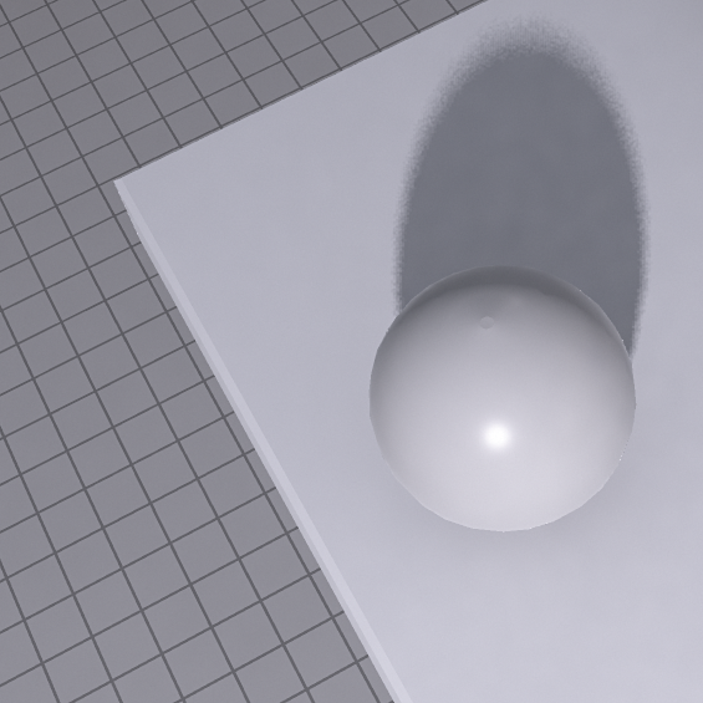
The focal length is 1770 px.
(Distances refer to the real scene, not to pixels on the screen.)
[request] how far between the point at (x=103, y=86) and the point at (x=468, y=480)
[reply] about 1256 millimetres
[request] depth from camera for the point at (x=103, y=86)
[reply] about 1560 millimetres
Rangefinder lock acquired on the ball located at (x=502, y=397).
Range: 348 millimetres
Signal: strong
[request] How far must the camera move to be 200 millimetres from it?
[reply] 148 millimetres
